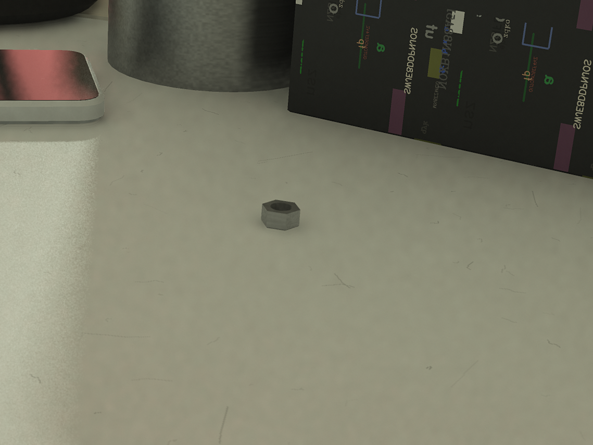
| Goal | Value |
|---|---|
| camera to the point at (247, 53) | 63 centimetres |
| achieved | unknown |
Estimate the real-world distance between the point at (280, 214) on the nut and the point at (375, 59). Around 10.6 centimetres.
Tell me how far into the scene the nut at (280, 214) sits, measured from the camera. Around 34.3 centimetres.
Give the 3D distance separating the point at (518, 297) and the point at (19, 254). Around 12.8 centimetres.
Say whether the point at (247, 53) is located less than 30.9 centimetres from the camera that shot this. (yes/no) No.
